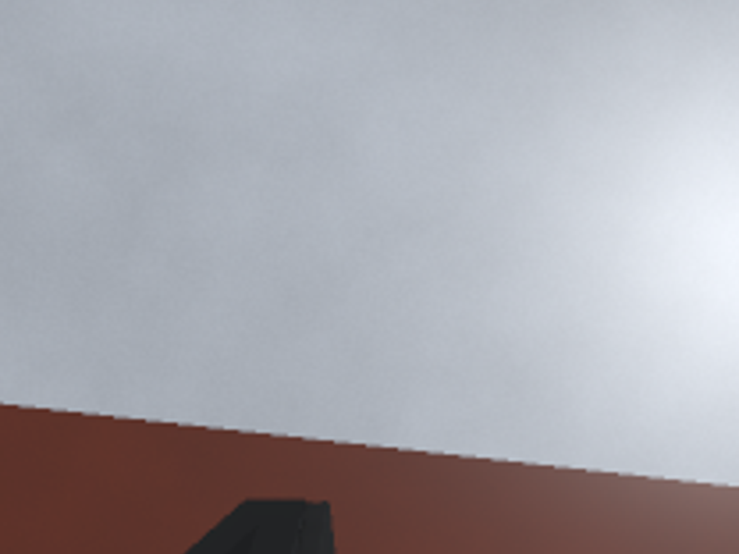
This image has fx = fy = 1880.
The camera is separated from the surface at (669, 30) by 36.2 centimetres.
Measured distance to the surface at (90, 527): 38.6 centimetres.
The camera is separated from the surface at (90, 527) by 38.6 centimetres.
